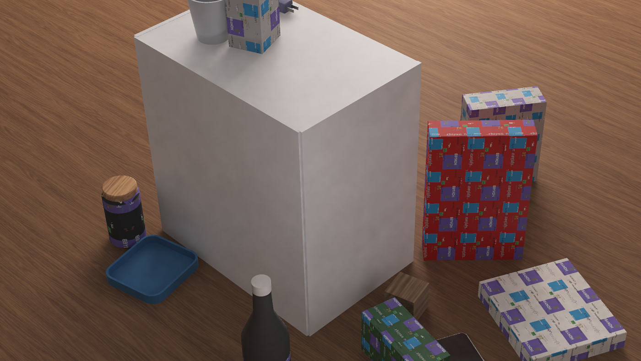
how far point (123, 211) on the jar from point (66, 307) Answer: 0.21m
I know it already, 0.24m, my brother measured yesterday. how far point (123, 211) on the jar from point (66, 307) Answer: 0.24m
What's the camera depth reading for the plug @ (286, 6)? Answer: 2.22m
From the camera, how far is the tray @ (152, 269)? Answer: 2.37m
